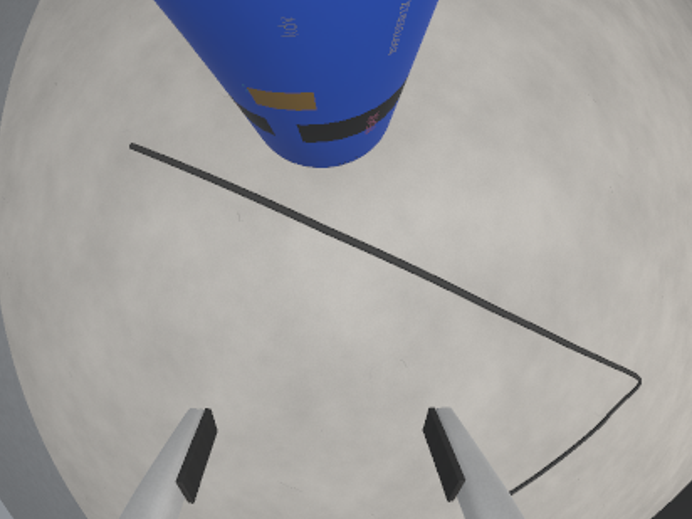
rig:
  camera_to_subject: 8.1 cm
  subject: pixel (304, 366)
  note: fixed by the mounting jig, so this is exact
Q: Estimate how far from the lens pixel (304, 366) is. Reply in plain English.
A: That's 8.1 cm.
